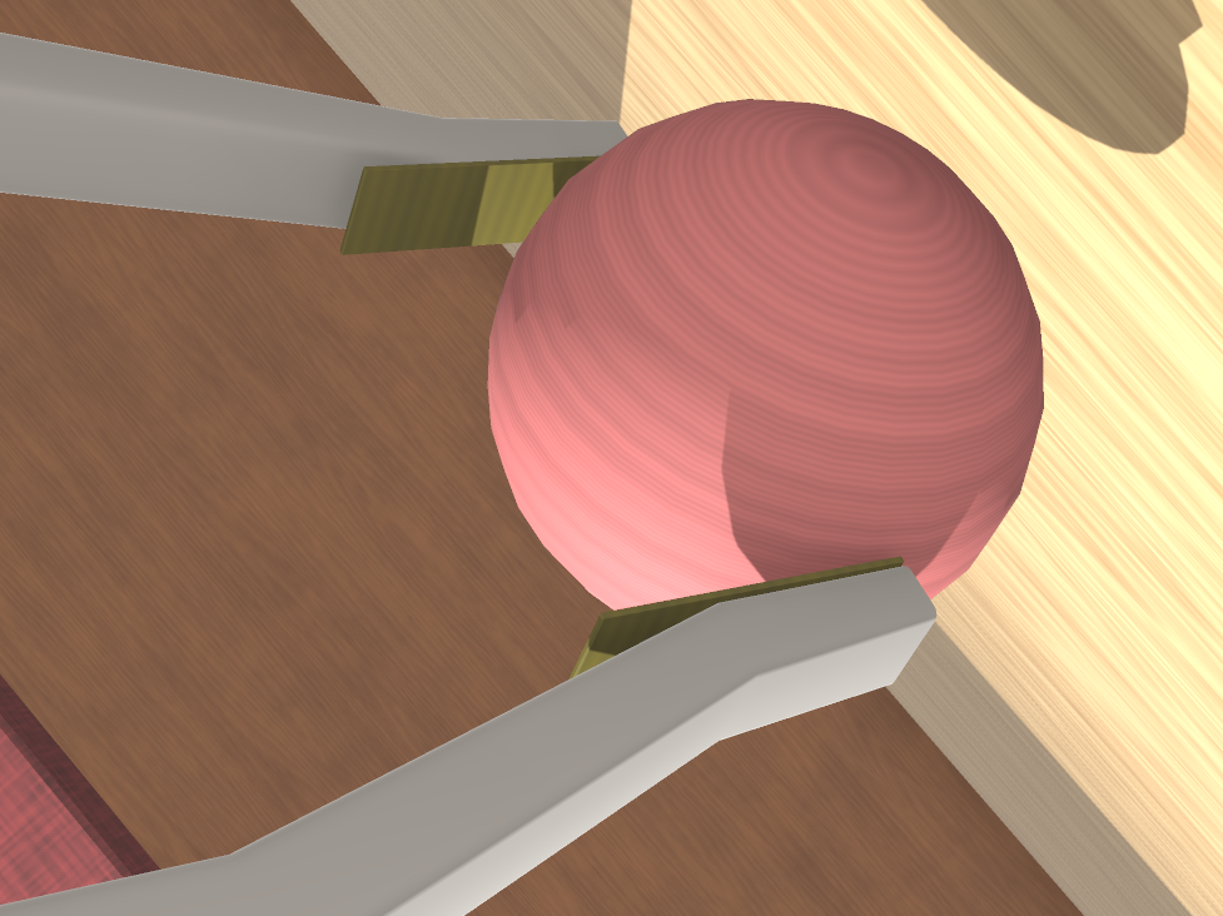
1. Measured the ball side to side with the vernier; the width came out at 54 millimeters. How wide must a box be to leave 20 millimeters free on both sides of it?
94 millimeters
